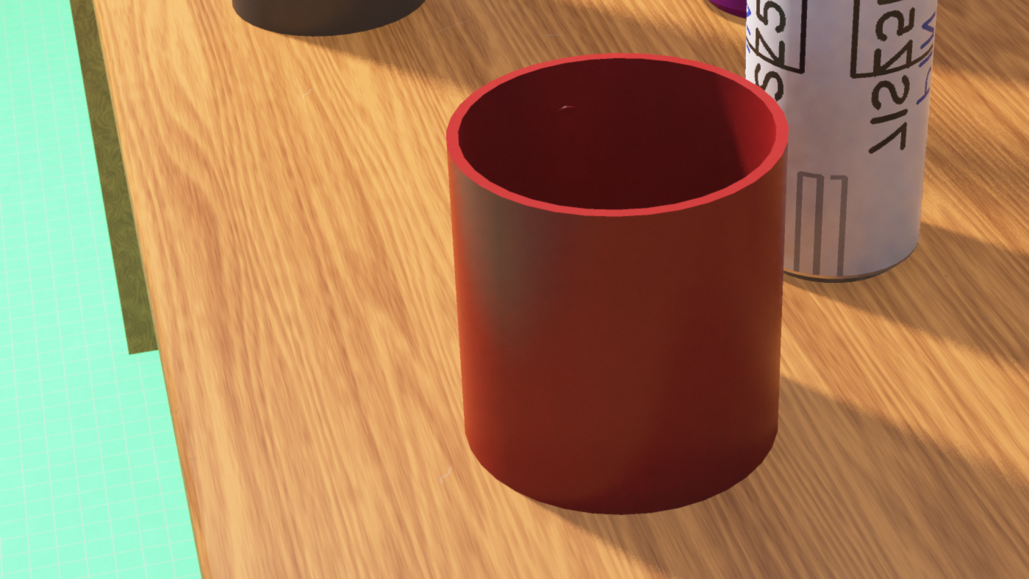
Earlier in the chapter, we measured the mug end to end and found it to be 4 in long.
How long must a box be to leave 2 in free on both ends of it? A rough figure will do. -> Going by the figure you gave, it's 8 in.
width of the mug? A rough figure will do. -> The physical width of the mug comes out to 3 in.
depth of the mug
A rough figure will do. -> The mug has a depth from the camera of 16 in.
